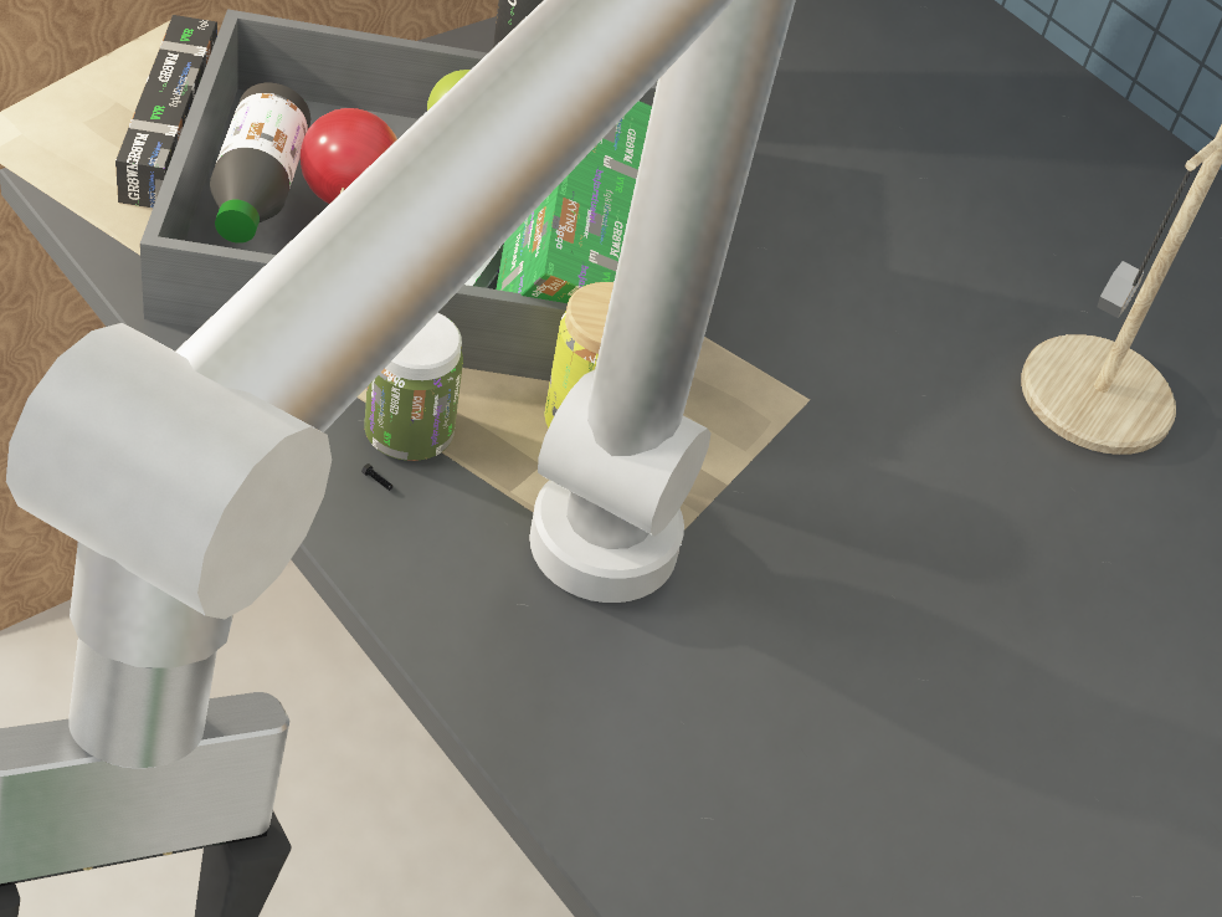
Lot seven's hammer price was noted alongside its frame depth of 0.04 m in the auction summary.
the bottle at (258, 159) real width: 0.06 m
